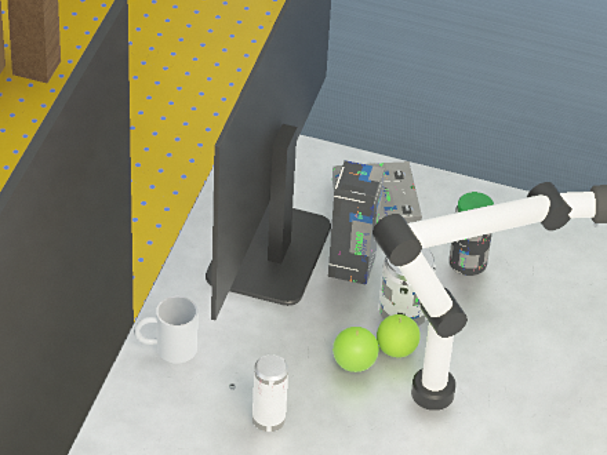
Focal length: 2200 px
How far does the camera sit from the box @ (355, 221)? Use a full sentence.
Relative to the camera, the box @ (355, 221) sits at a depth of 11.9 ft.
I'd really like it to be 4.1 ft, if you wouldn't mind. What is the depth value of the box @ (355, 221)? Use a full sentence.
The box @ (355, 221) has a depth from the camera of 11.9 ft.
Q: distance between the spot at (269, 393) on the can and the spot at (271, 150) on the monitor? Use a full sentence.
The vector from the spot at (269, 393) on the can to the spot at (271, 150) on the monitor has a length of 1.3 ft.
